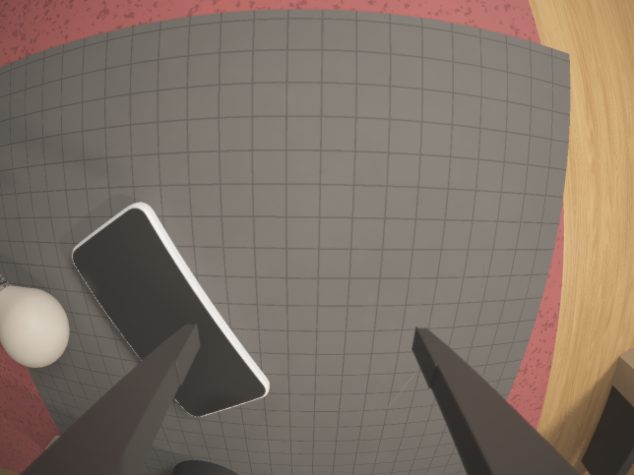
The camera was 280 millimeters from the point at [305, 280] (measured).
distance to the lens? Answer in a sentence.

You said it's 280 millimeters.

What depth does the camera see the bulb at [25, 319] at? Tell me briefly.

220 millimeters.

